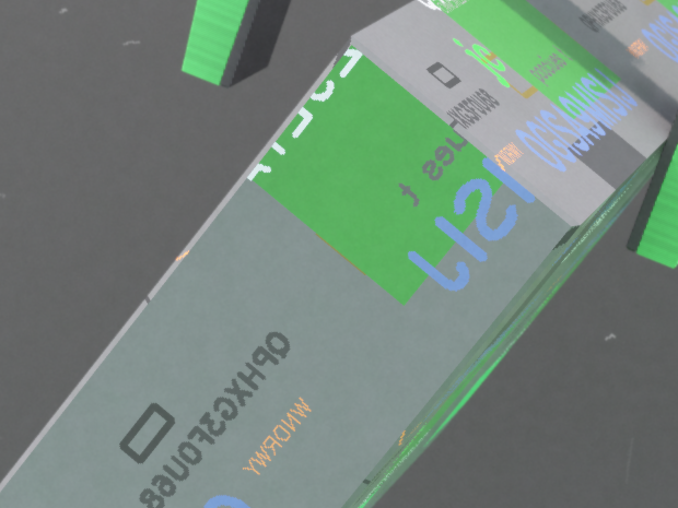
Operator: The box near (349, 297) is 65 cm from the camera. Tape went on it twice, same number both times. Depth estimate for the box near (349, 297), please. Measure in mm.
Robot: 650
